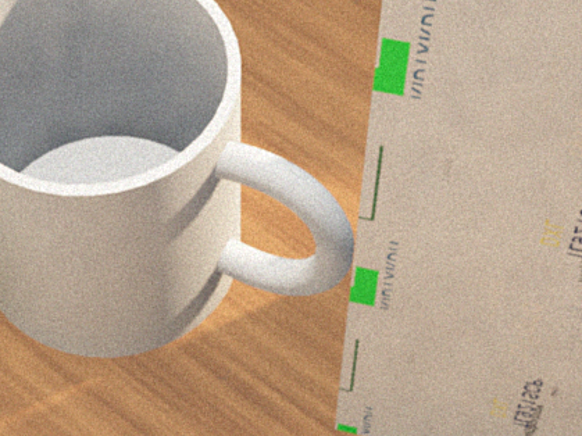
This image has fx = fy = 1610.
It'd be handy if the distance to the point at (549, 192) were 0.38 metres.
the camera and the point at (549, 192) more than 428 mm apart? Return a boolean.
False
